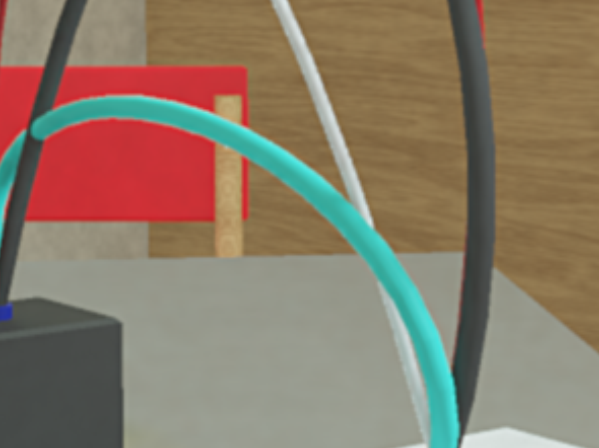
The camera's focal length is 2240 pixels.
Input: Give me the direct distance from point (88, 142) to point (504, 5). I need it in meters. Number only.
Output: 1.974
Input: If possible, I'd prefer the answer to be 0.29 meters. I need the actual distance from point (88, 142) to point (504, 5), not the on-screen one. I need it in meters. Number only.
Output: 1.974
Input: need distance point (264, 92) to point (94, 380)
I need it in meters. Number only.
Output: 3.85
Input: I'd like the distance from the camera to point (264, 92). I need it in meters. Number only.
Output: 4.685
